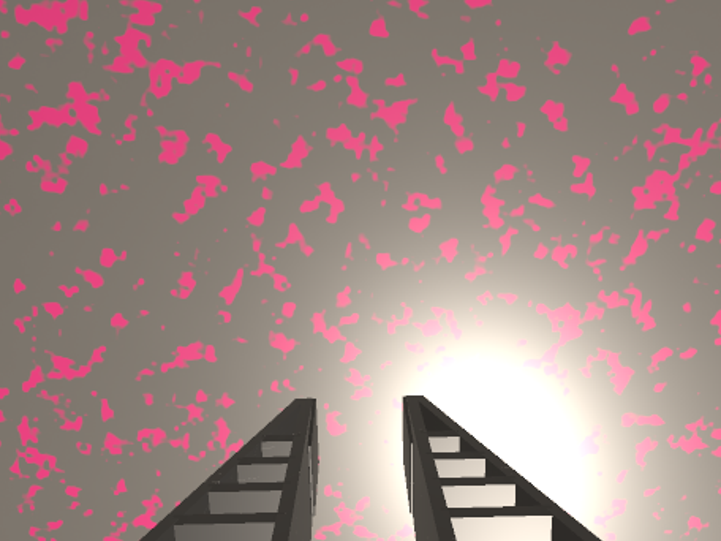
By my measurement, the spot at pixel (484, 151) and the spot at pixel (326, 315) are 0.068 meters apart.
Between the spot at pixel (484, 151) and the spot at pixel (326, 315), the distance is 0.068 meters.
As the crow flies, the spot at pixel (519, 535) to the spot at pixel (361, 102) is 0.134 meters.
